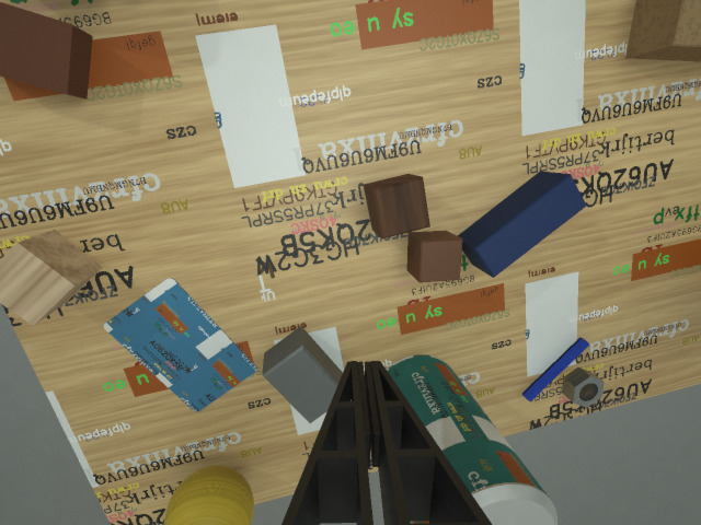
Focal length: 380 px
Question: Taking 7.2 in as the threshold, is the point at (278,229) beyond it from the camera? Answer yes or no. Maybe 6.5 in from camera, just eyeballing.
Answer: Yes

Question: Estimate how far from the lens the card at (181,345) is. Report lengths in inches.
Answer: The card at (181,345) sits 9.8 in from the camera.

